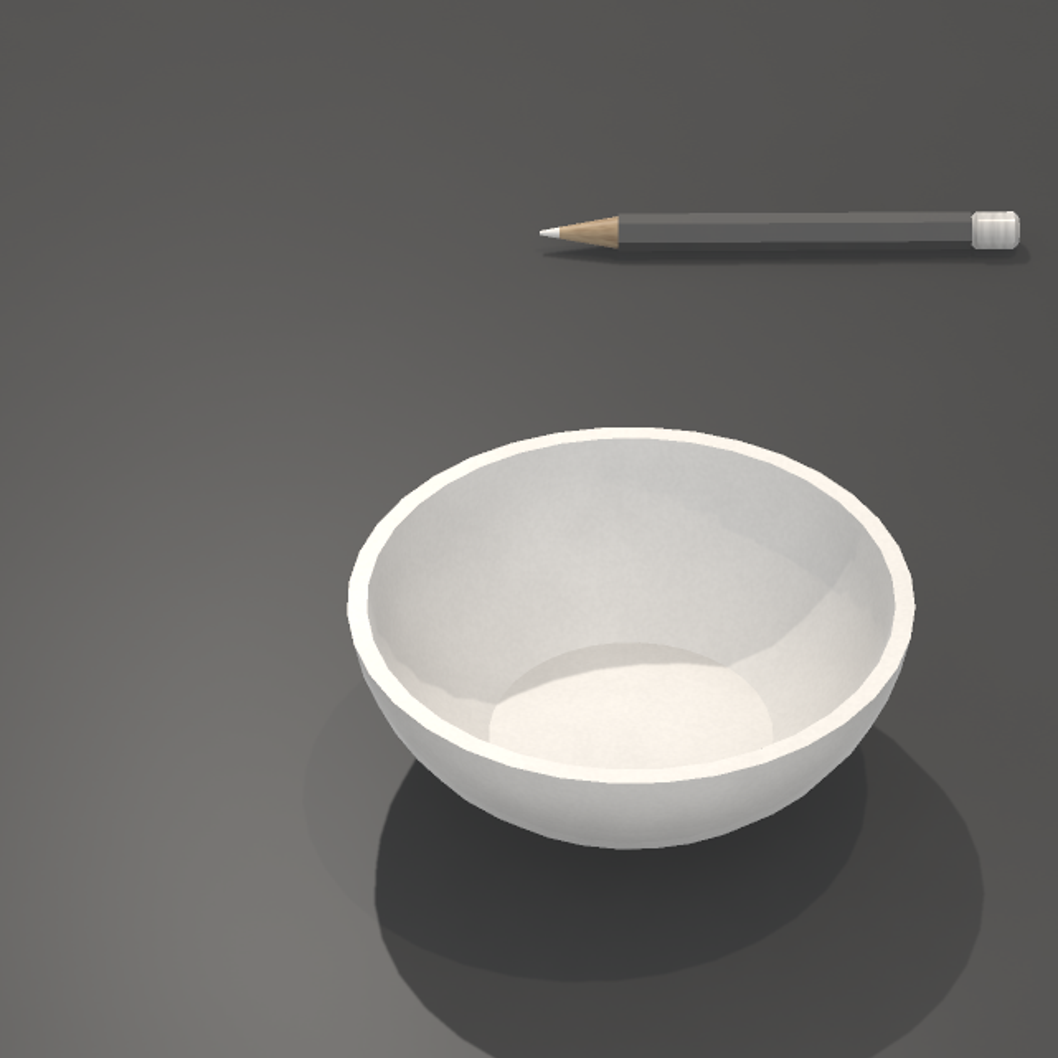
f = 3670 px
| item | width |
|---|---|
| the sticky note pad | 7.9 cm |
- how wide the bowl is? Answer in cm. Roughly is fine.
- about 8 cm
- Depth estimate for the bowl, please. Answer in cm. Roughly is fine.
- about 60 cm
